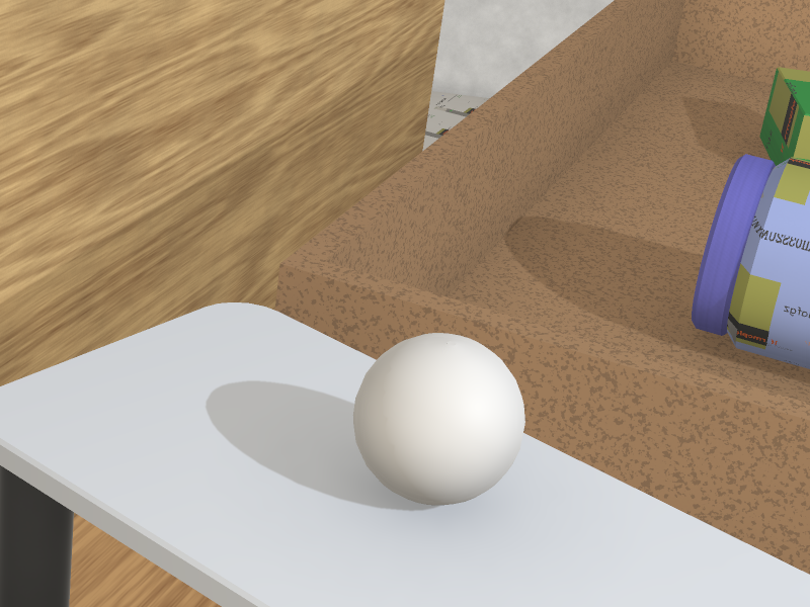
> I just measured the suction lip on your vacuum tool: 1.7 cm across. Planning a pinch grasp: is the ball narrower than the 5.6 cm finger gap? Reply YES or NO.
YES
